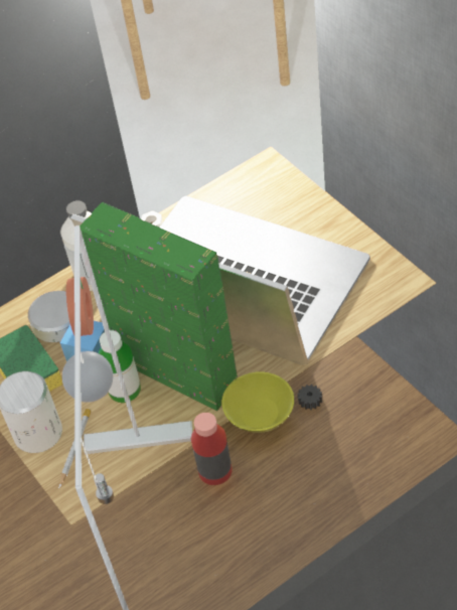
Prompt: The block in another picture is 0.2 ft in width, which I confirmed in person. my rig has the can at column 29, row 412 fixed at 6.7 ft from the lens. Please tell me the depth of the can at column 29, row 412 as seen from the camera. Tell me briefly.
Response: The z-distance from the camera to the can at column 29, row 412 is 6.7 ft.

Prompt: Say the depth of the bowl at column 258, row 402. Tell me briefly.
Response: In camera coordinates, the bowl at column 258, row 402 has a depth of 7.1 ft.

